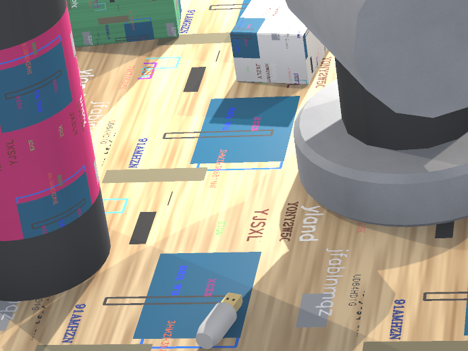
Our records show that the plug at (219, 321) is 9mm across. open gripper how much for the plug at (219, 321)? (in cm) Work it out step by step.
Actual size = 0.9 cm (your figure)
Answer: 0.9 cm
